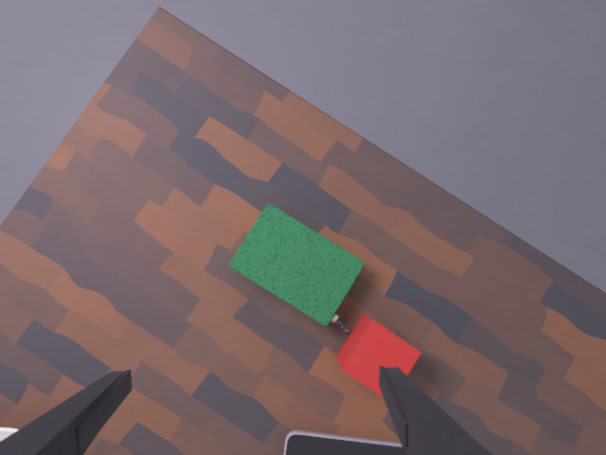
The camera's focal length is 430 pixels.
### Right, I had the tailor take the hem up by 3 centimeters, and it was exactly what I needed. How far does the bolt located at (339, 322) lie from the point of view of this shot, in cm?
43.8

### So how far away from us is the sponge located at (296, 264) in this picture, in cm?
41.9

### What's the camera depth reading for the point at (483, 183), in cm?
113.8

